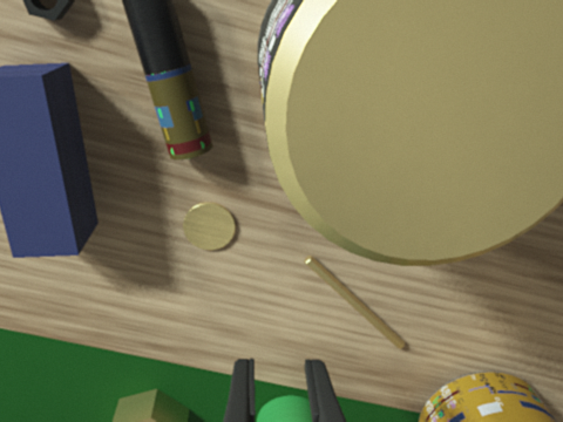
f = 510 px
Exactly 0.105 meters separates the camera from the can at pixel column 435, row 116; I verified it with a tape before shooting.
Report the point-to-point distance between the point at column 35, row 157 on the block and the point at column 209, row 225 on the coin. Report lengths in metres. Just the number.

0.079

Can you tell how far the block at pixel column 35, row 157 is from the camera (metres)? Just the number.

0.184

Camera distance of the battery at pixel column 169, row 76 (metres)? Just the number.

0.187

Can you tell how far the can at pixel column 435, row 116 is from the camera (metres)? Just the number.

0.105

